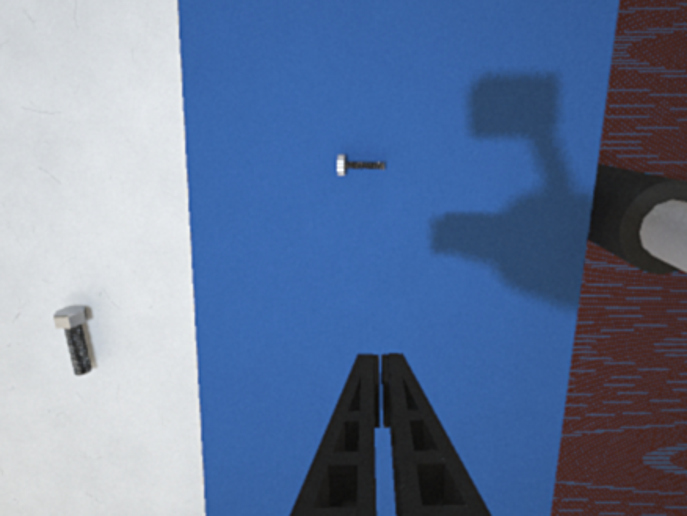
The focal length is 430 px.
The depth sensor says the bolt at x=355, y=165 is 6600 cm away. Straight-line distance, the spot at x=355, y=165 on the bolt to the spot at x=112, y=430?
40.1 cm.
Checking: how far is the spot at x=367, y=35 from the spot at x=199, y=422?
43.6 cm.
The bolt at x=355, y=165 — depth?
About 38.5 cm, going by the photo. Is 6600 cm a typo?
